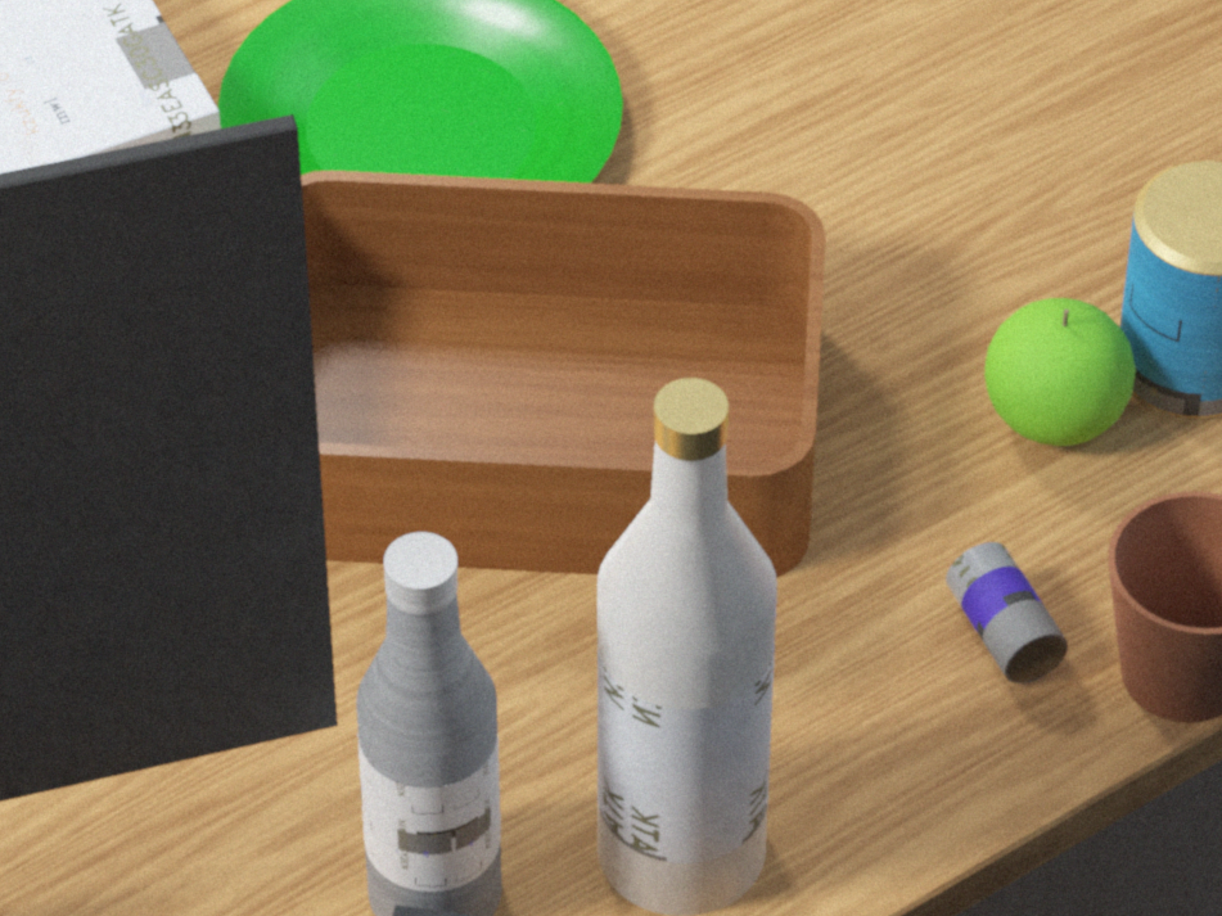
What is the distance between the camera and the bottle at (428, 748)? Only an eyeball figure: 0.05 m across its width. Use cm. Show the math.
Physical span ≈ 5.9 cm
Opposite edges: (358, 734), (497, 729)
Span in the image = √((497 − 358)² + (734 − 729)²) = 139 px
Focal length ≈ 4900 px
Depth = focal length × physical span / span in the image = 4900 × 5.9 / 139 = 208.0 cm
